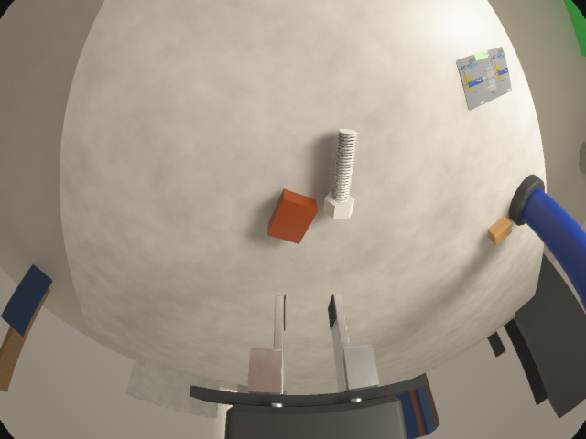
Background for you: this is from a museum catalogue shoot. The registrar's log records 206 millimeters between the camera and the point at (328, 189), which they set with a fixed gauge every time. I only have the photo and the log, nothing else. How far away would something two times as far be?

That would be 412 millimeters.

